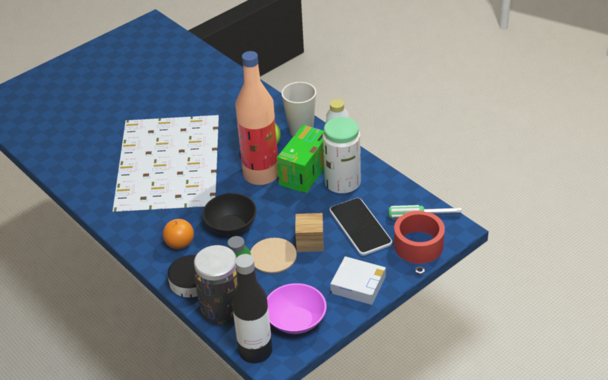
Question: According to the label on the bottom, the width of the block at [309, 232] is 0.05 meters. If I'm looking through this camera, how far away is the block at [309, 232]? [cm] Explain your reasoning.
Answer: Actual span ≈ 5.0 cm (your figure)
Edge pixels: (295, 232), (323, 232)
Span in pixels = 323 - 295 = 28 px
Focal length ≈ 1050 px
Distance from the camera = focal length · actual span / span in pixels = 1050 · 5.0 / 28 = 187.5 cm
